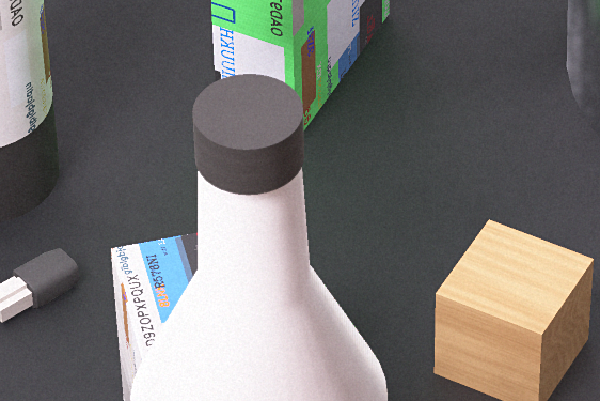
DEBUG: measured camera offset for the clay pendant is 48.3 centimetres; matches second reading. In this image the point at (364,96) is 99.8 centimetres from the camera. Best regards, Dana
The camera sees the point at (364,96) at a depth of 99.8 centimetres.
